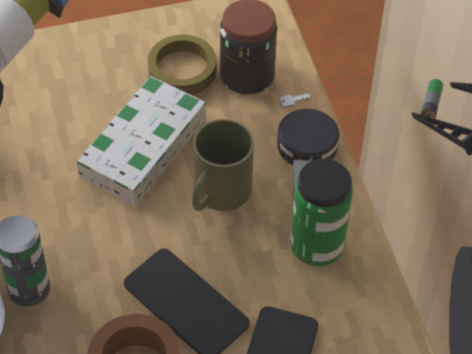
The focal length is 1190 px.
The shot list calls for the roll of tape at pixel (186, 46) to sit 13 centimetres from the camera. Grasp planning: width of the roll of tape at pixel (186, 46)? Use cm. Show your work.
Distance from the camera ≈ 172.1 cm
Opposite edges: (152, 47), (215, 75)
Size in the image = sqrt((215 - 152)^2 + (75 - 47)^2) = 69 px
Real size = distance from the camera * size in the image / focal length = 172.1 * 69 / 1190 = 10.0 cm
